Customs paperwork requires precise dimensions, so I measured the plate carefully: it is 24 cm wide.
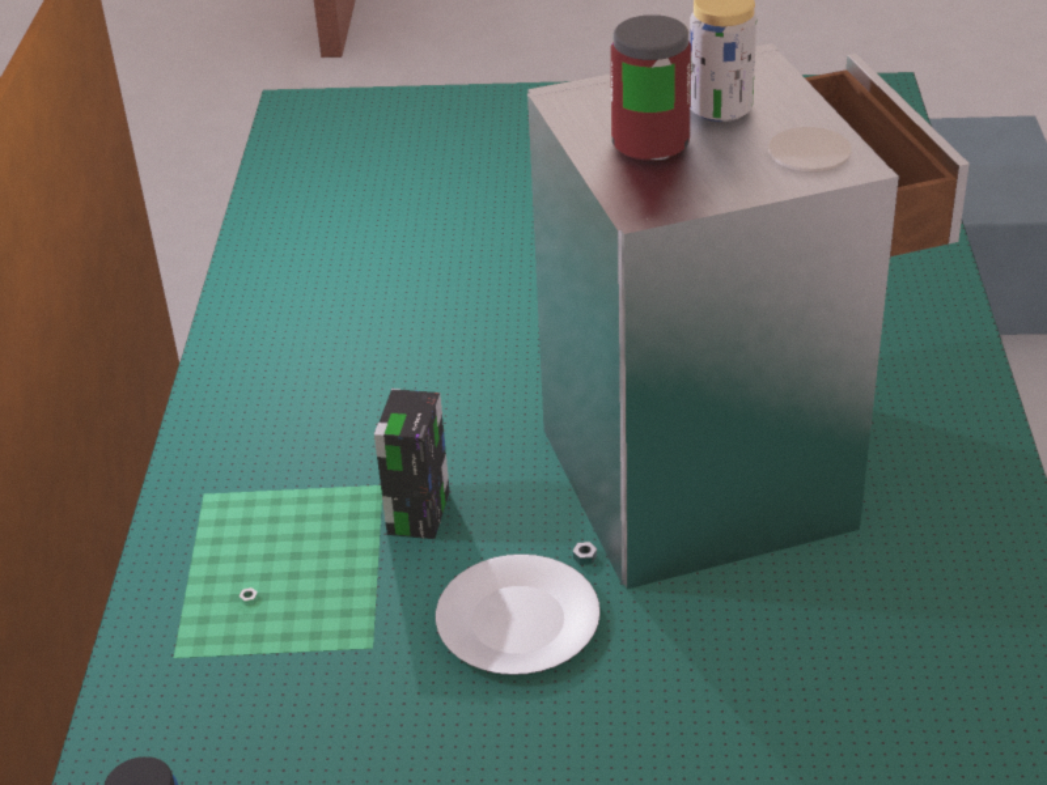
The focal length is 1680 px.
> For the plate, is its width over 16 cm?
Yes
